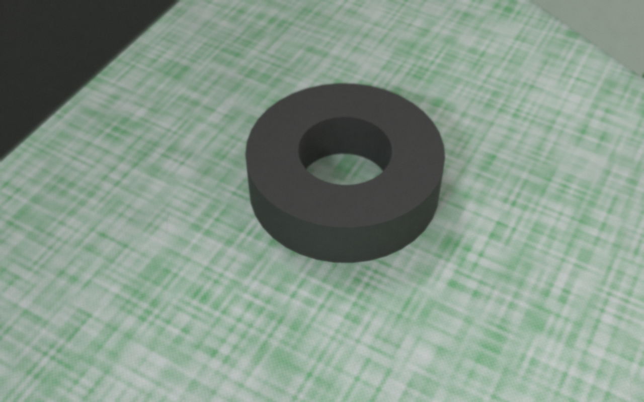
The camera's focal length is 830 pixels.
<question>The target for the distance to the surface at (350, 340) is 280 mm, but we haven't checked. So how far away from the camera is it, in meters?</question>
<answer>The surface at (350, 340) has a depth from the camera of 0.257 m.</answer>
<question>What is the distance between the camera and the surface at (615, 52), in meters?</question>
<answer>The surface at (615, 52) sits 0.341 m from the camera.</answer>
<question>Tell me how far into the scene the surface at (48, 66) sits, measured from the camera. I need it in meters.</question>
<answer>The depth of the surface at (48, 66) is 0.567 m.</answer>
